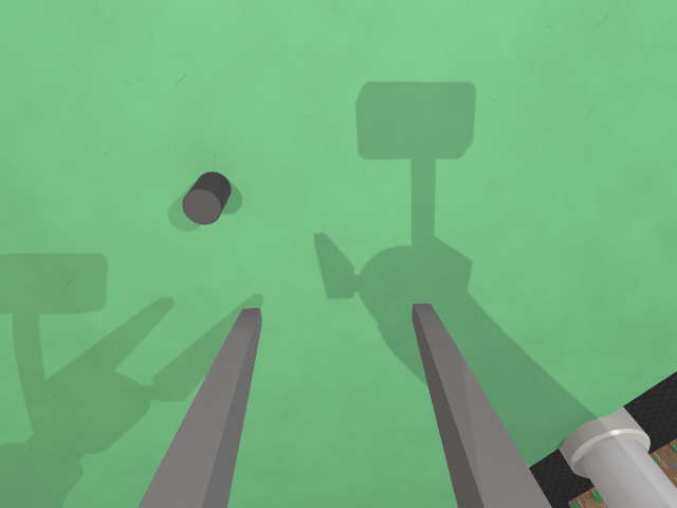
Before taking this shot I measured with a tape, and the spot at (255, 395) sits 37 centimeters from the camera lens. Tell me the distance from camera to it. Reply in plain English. The depth of the spot at (255, 395) is 37 centimeters.
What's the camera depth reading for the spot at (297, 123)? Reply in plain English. The scene depth at the spot at (297, 123) is 25 centimeters.
